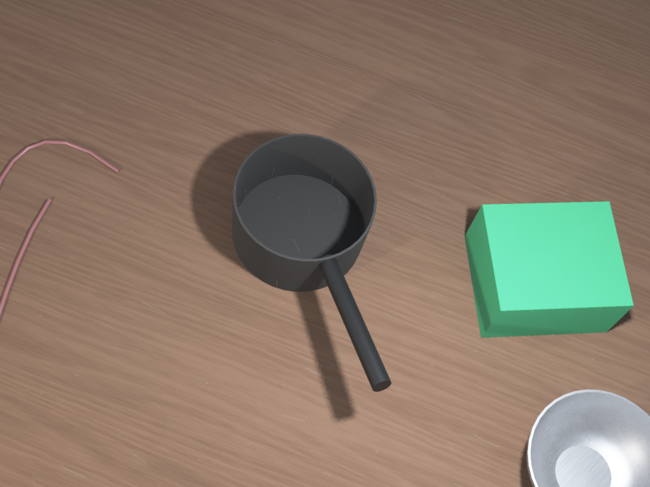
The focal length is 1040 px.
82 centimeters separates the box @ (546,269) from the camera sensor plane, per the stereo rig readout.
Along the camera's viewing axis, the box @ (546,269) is 82 centimeters out.
